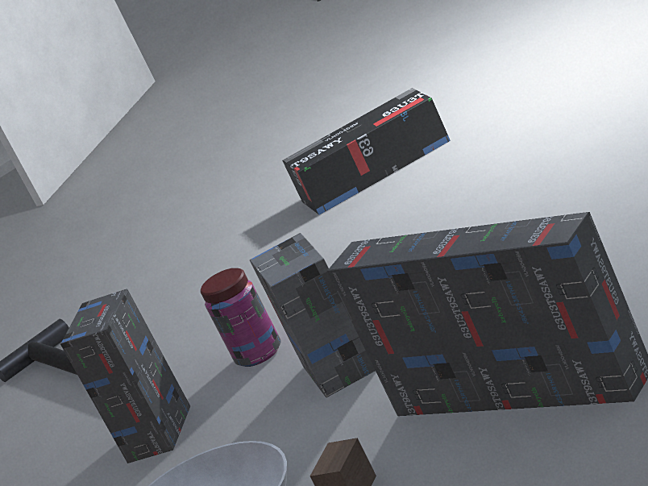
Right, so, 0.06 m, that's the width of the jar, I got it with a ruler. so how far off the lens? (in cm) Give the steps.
Real span ≈ 6.0 cm (given)
Edge pixels: (217, 329), (263, 306)
Span in pixels = √((263 − 217)² + (329 − 306)²) = 51 px
Focal length ≈ 1970 px
Distance from the camera = focal length × real span ÷ span in pixels = 1970 × 6.0 ÷ 51 = 231.8 cm
